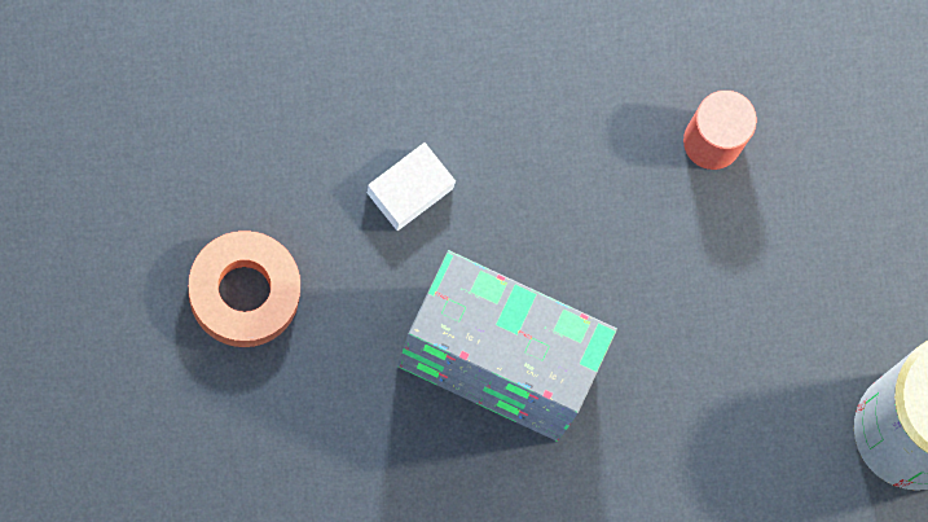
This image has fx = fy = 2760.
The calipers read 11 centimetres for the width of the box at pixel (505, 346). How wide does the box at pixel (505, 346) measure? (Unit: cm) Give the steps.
Actual size = 11.0 cm (given)
Answer: 11.0 cm
